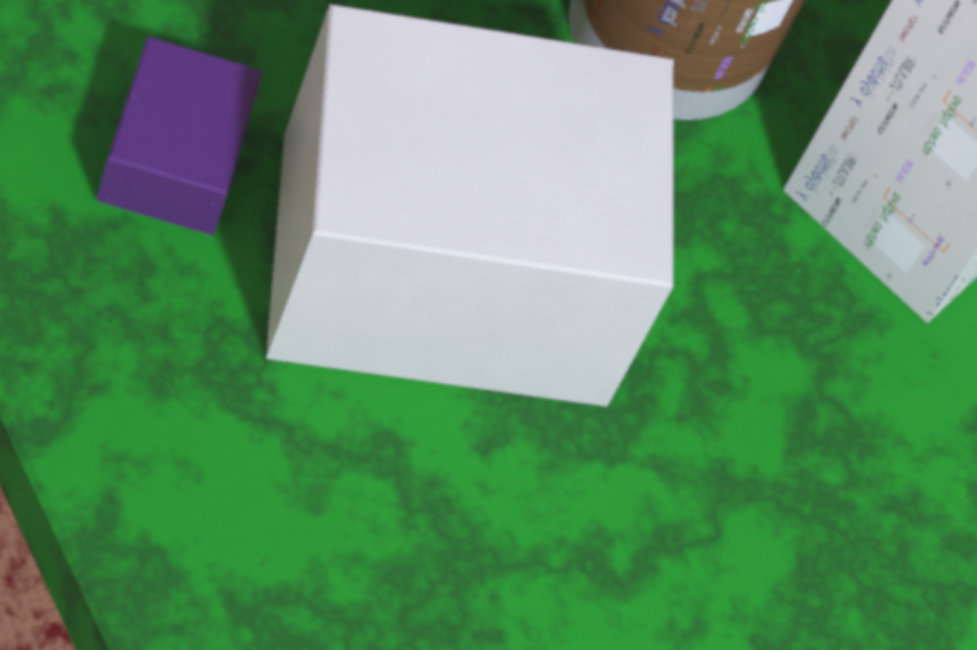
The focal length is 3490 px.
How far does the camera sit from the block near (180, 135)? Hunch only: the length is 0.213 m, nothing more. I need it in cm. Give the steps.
Actual span ≈ 4.7 cm
Edges: (155, 217), (204, 54)
Span in the image = √((204 - 155)² + (217 - 54)²) = 170 px
Depth = focal length · actual span / span in the image = 3490 · 4.7 / 170 = 96.5 cm
